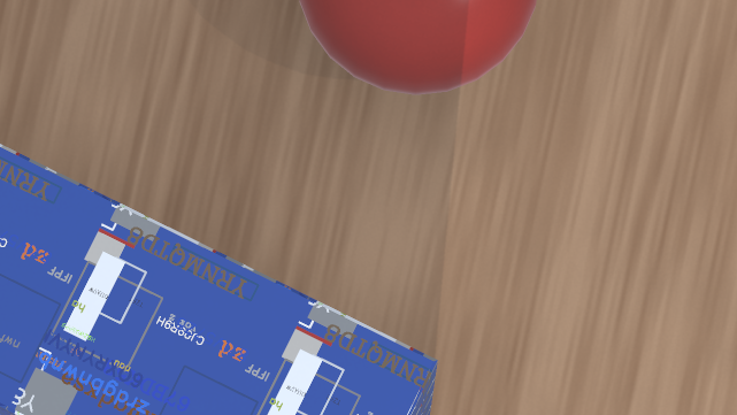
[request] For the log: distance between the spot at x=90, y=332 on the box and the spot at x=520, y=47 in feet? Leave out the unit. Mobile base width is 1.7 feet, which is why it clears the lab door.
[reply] 0.9
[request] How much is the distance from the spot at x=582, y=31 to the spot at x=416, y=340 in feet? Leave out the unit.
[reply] 0.3
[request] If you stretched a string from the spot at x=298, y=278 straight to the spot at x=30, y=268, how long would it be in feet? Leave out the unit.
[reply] 0.8
